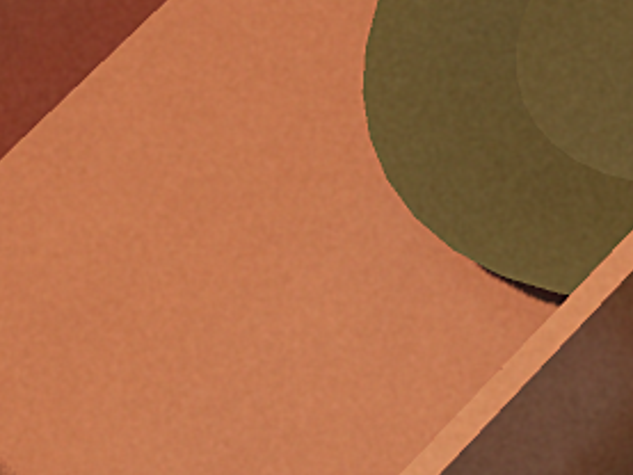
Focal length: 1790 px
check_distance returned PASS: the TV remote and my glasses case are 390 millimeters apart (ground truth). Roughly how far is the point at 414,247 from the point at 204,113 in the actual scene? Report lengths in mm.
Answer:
130 millimeters
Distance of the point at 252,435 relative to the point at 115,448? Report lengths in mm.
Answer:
55 millimeters
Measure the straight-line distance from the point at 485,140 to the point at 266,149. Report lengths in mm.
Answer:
99 millimeters
